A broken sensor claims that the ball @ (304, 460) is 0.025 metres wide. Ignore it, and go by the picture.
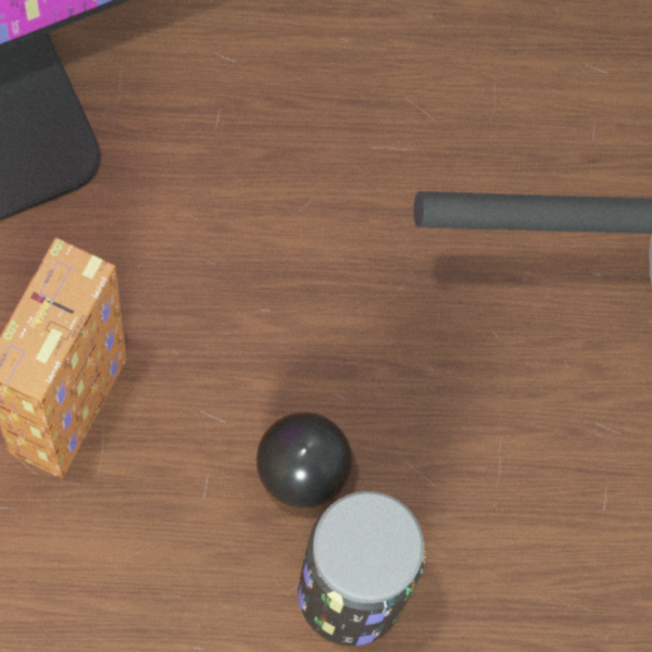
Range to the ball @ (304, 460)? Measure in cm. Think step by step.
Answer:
Actual size ~ 5.9 cm
Opposite edges: (256, 460), (352, 460)
Apparent size = 352 - 256 = 96 px
Focal length ~ 2030 px
Depth = focal length * actual size / apparent size = 2030 * 5.9 / 96 = 124.8 cm
